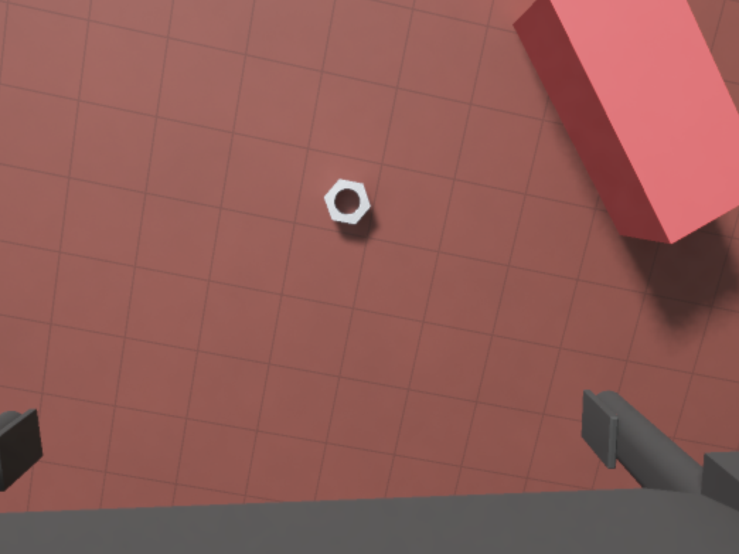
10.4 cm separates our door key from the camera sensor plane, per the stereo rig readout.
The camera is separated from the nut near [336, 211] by 25.5 cm.
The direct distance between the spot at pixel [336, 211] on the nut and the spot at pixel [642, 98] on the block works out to 11.6 cm.
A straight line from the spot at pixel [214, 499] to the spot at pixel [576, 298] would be 17.8 cm long.
